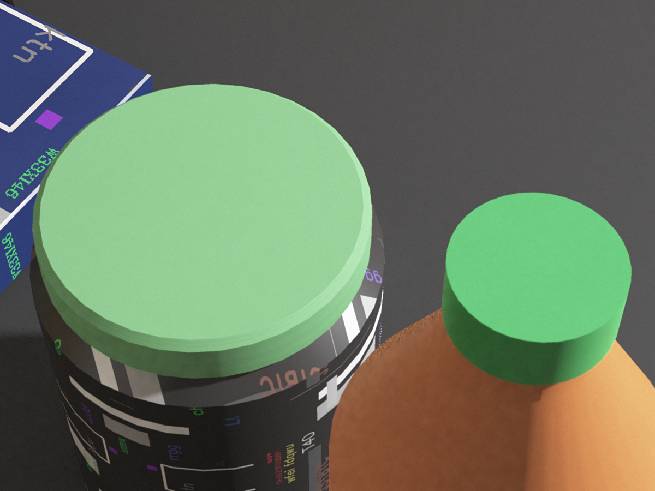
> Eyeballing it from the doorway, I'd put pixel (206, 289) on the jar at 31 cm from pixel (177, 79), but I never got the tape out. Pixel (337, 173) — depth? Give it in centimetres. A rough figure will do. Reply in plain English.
The scene depth at pixel (337, 173) is 37 cm.
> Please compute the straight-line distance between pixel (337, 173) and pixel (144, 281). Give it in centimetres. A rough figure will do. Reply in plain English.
A string stretched from pixel (337, 173) to pixel (144, 281) would measure 5 cm.
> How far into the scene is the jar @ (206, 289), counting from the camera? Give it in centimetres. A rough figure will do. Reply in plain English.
Along the camera's viewing axis, the jar @ (206, 289) is 35 cm out.
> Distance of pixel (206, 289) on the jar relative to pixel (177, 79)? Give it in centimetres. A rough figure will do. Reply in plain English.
The straight-line distance between pixel (206, 289) on the jar and pixel (177, 79) is 22 cm.
